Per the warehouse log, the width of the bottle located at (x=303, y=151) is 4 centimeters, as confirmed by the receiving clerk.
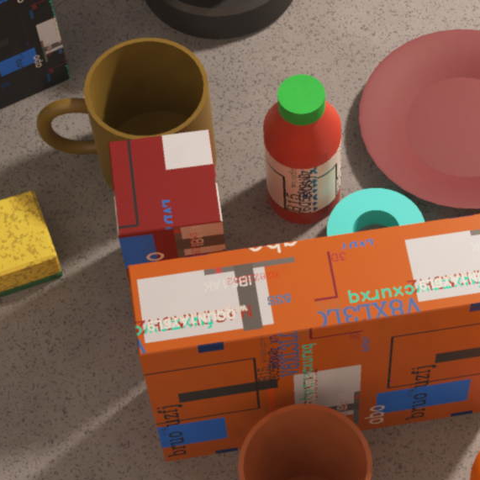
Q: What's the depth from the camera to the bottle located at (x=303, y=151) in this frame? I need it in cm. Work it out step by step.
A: Actual size ≈ 4.0 cm (your figure)
Opposite edges: (264, 149), (340, 149)
Apparent size = 340 - 264 = 76 px
Focal length ≈ 1550 px
Distance from the camera = focal length · actual size / apparent size = 1550 · 4.0 / 76 = 81.6 cm
